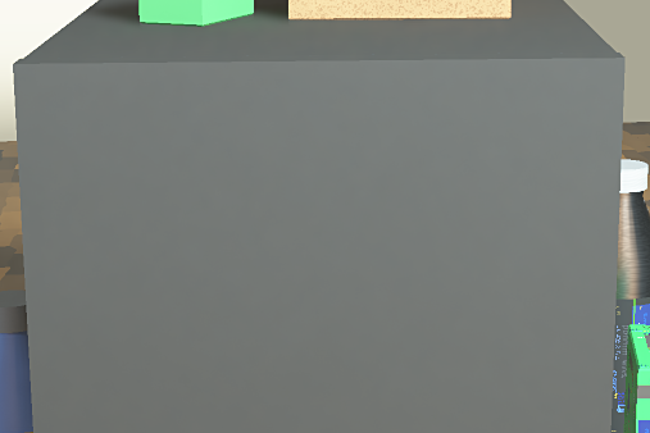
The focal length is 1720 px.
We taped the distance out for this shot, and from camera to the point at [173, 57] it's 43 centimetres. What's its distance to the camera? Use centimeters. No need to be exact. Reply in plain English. Based on your figure, 43 centimetres.
